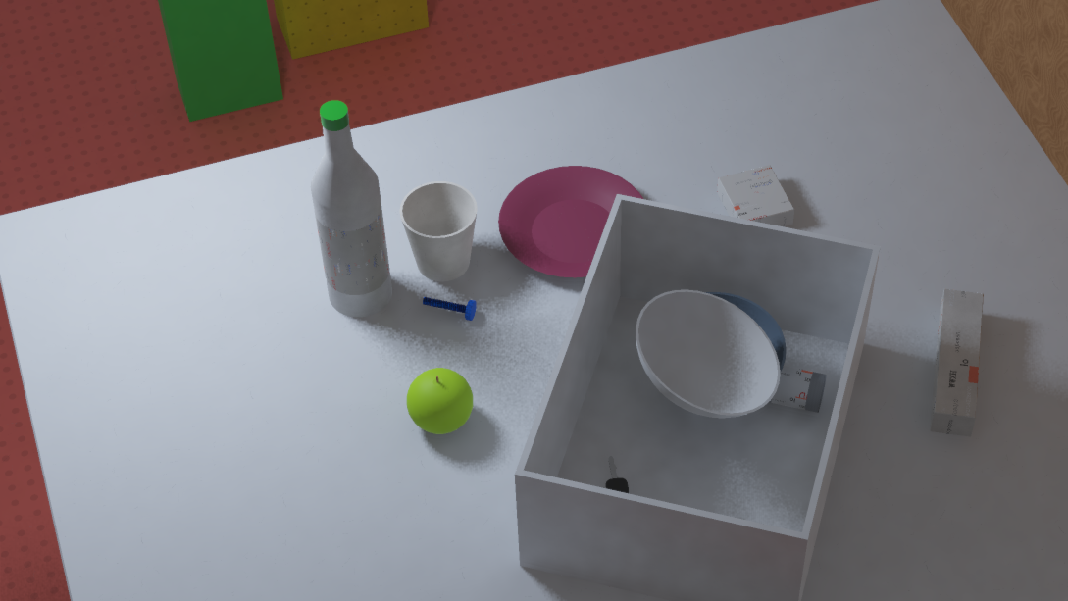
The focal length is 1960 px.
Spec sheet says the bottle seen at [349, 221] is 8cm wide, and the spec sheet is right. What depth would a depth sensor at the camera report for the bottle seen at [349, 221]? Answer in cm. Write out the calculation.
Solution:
Physical span ≈ 8.0 cm, as given
Opposite edges: (315, 213), (381, 203)
Span in pixels = √((381 - 315)² + (213 - 203)²) = 67 px
Depth = focal length × physical span / span in pixels = 1960 × 8.0 / 67 = 234.0 cm
